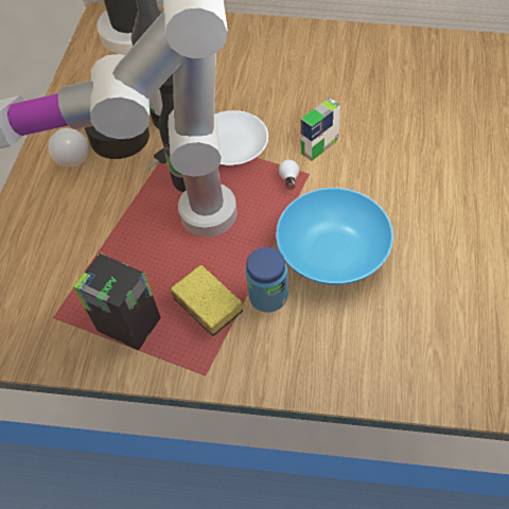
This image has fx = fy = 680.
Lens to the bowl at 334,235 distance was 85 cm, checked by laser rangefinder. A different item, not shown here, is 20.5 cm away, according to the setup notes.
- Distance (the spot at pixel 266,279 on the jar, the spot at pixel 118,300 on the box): 15.4 cm
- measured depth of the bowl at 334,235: 85 cm
